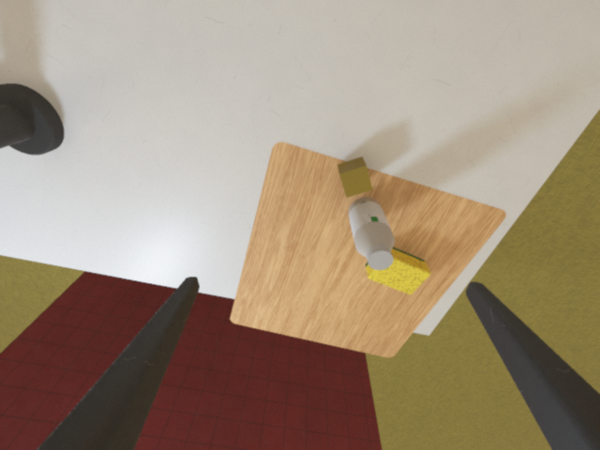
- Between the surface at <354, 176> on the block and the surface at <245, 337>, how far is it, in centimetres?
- Roughly 69.8 centimetres.
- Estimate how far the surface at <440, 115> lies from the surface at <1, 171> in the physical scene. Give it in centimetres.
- approx 64.8 centimetres
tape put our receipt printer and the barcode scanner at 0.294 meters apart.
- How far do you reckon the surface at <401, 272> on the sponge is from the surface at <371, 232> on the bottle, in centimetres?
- I get 14.6 centimetres.
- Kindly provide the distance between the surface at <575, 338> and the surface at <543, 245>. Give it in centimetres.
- I'd say 90.4 centimetres.
